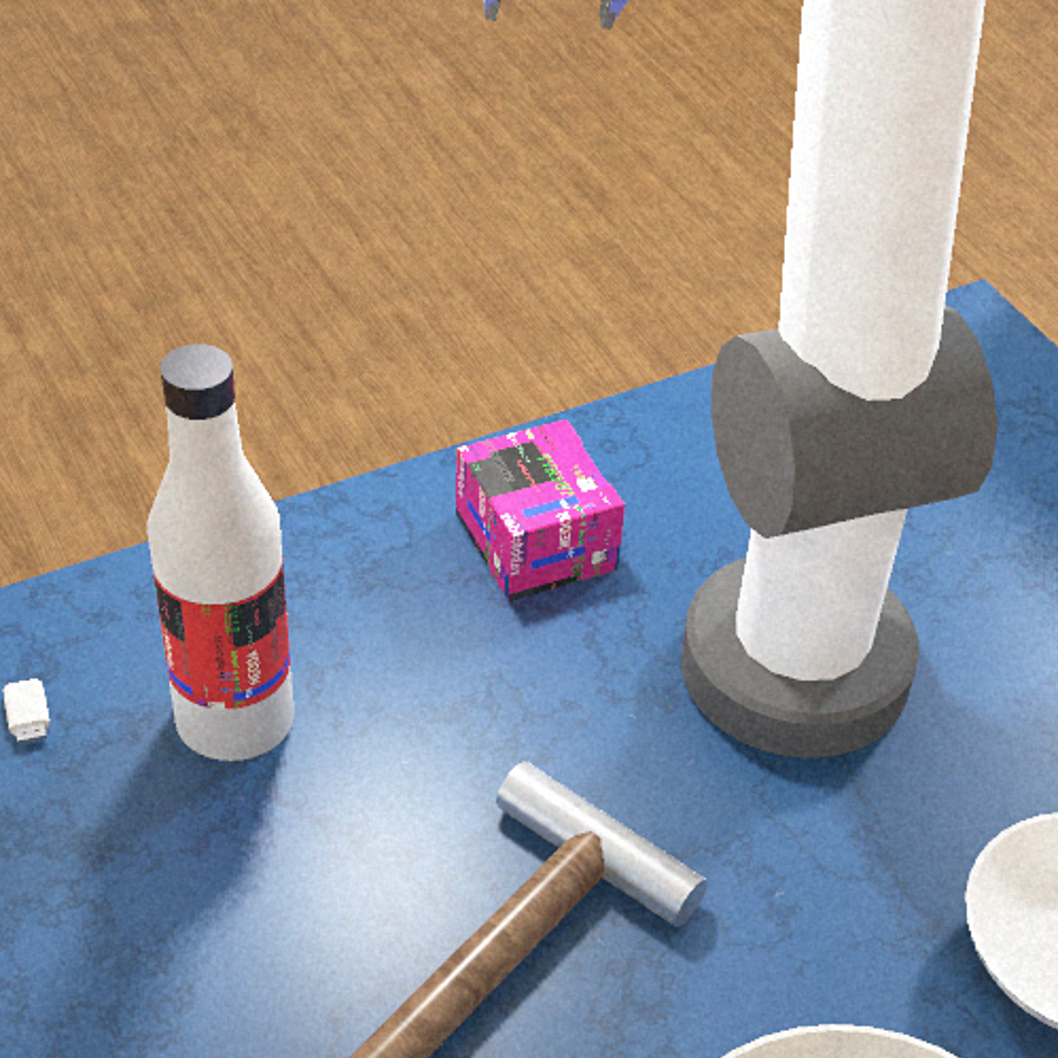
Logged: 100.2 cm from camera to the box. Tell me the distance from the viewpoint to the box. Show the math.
Distance from the camera = 100.2 cm, as given
Answer: 100.2 cm
